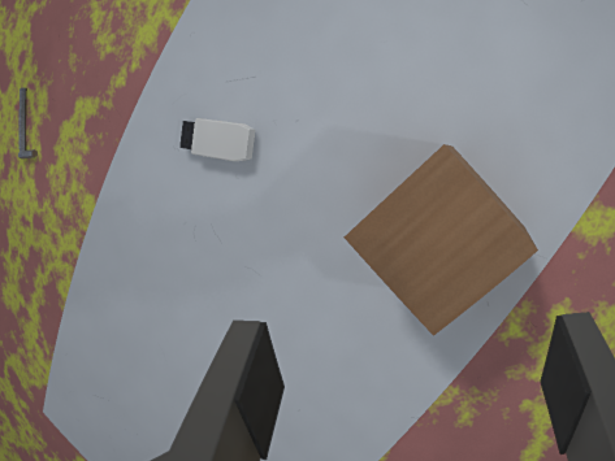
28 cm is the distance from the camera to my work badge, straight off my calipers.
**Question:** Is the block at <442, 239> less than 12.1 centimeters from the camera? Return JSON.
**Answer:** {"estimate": false}

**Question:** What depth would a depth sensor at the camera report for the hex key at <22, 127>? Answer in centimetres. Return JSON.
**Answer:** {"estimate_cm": 28.3}

